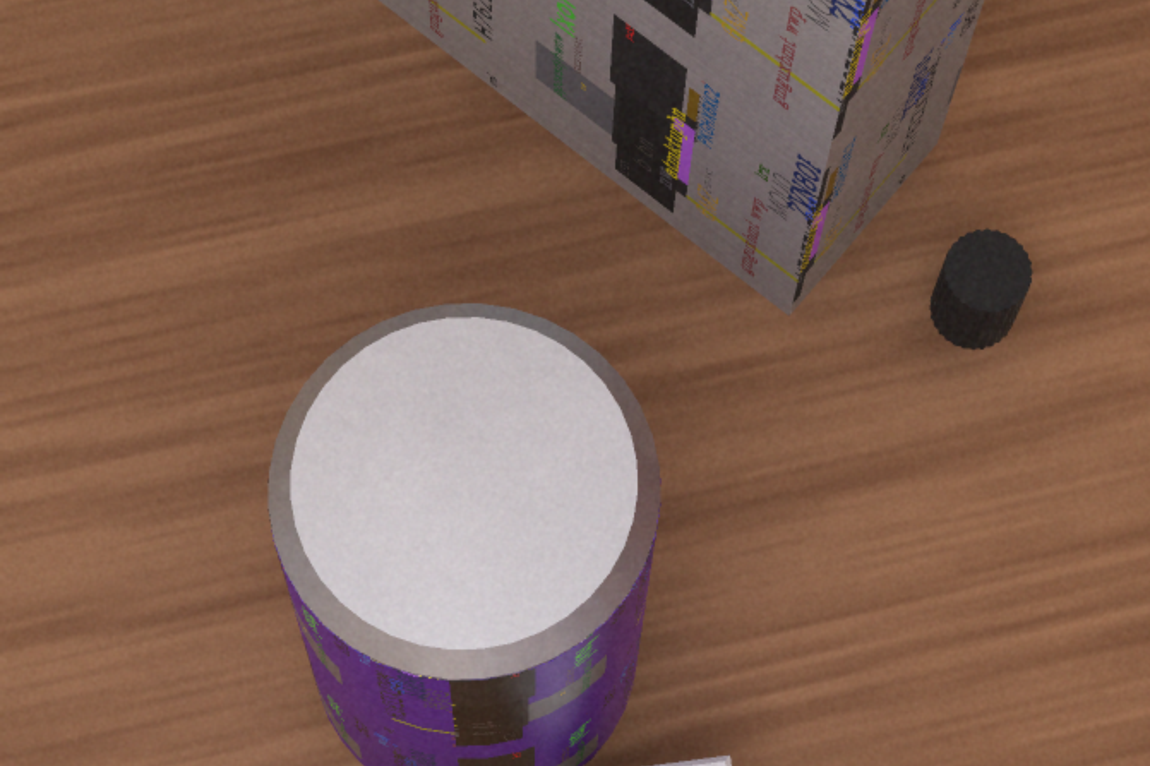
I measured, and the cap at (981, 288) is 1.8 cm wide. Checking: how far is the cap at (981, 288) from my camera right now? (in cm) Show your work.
True span: about 1.8 cm (your figure)
Edges: (939, 272), (1020, 305)
Span in pixels = sqrt((1020 - 939)^2 + (305 - 272)^2) = 87 px
Focal length: about 2930 px
Depth = focal length * true span / span in pixels = 2930 * 1.8 / 87 = 60.6 cm
